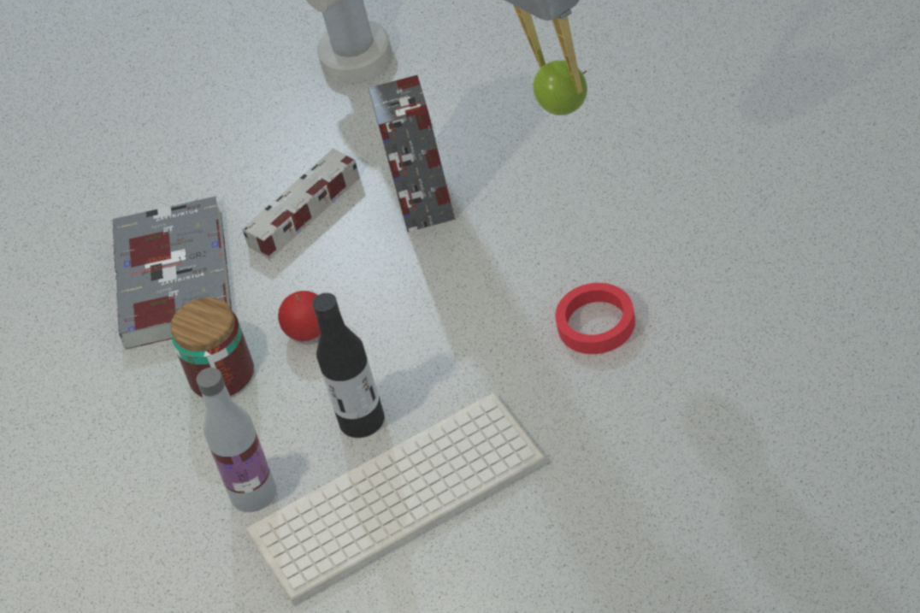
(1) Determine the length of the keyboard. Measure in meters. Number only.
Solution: 0.36
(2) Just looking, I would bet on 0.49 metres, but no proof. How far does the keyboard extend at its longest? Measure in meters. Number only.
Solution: 0.36
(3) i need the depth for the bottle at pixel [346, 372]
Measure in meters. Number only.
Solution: 2.94
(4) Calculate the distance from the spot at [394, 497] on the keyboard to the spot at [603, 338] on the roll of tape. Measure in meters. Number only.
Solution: 0.34
